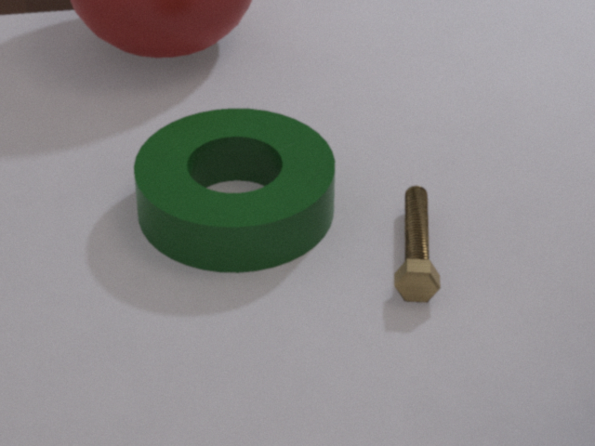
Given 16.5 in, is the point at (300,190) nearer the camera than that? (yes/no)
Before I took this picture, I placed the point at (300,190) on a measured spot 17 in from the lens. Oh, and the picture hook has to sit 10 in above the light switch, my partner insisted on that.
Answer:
no
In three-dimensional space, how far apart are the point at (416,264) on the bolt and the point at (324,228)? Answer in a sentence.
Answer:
Measured point to point, the point at (416,264) on the bolt and the point at (324,228) are 1.7 in apart.
